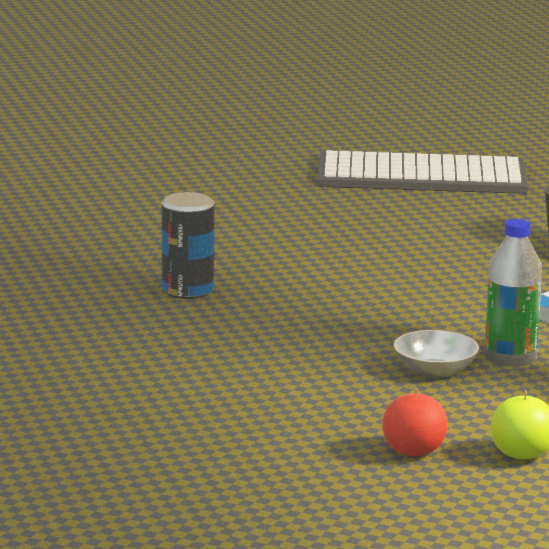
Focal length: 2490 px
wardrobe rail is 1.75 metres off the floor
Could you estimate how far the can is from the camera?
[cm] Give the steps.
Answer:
Actual span ~ 13.3 cm
Endpoints: (188, 192), (188, 298)
Span in pixels = 298 - 192 = 106 px
Distance from the camera = focal length * actual span / span in pixels = 2490 * 13.3 / 106 = 312.4 cm
